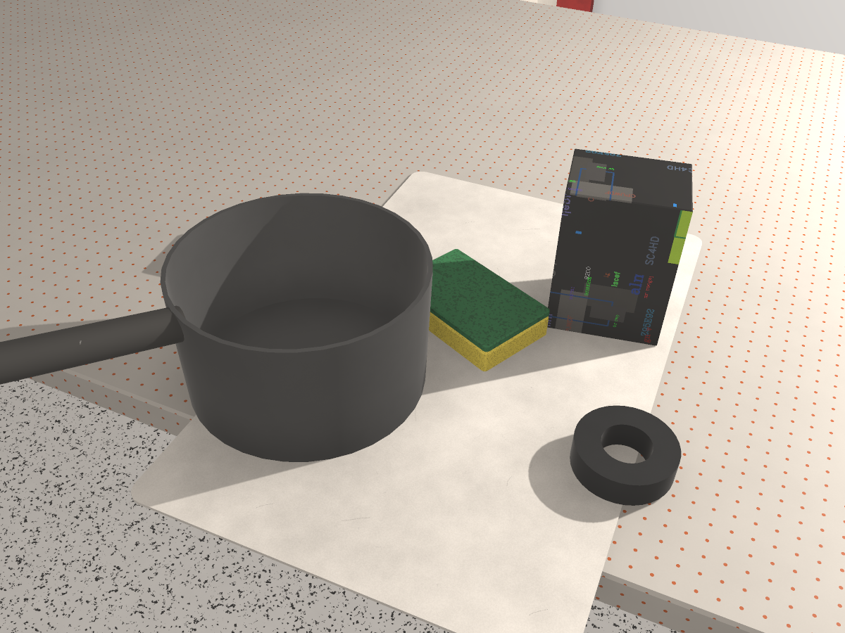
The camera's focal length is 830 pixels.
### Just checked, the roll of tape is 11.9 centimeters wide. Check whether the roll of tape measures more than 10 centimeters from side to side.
Yes.

